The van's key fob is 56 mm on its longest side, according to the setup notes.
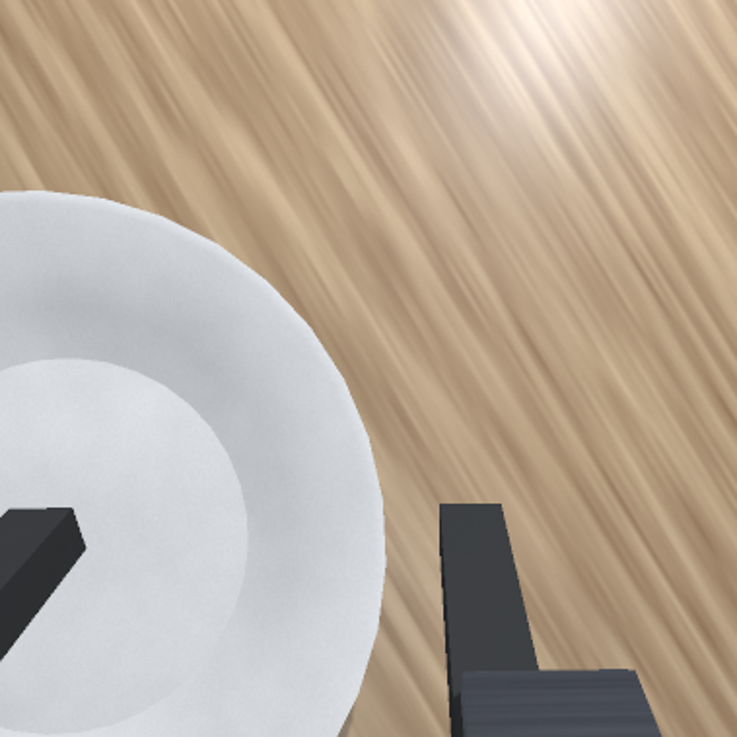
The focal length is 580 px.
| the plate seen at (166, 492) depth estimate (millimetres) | 167 |
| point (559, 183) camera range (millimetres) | 177 |
